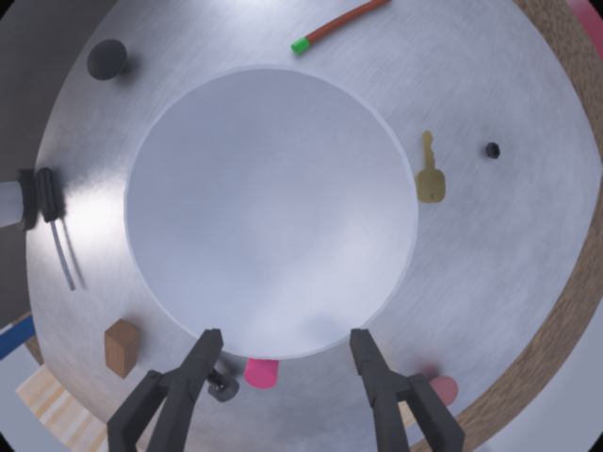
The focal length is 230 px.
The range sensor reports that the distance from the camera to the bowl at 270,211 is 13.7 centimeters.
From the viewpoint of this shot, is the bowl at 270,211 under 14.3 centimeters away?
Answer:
yes
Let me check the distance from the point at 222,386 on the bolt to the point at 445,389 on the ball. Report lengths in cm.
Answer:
Straight line: 20.5 centimeters.
